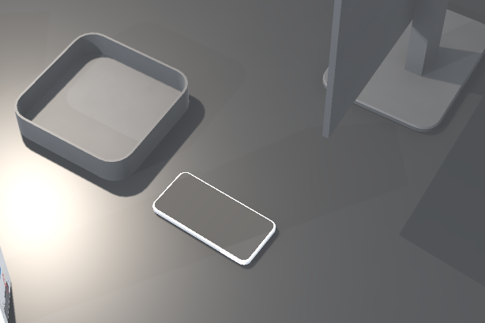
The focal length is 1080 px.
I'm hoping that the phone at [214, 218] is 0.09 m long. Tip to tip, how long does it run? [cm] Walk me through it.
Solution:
Depth ≈ 130.7 cm
Edge pixels: (167, 188), (262, 246)
Span in the image = √((262 - 167)² + (246 - 188)²) = 111 px
Actual span = depth · span in the image / focal length = 130.7 · 111 / 1080 = 13.4 cm
